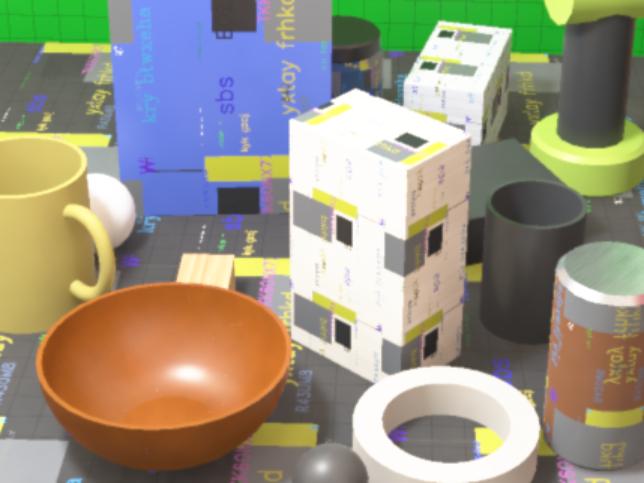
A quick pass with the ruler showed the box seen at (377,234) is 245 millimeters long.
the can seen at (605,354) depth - 1164 millimeters.
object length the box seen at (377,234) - 245 millimeters.
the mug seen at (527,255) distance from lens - 1338 millimeters.
